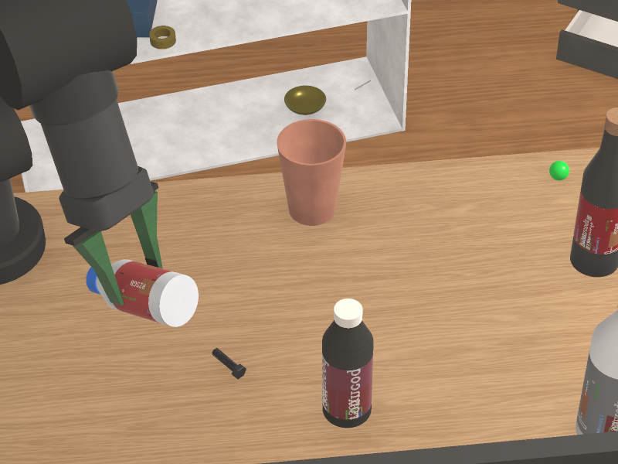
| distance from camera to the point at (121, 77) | 3.5 m |
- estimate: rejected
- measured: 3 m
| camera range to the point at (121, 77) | 3 m |
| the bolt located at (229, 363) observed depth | 1.5 m |
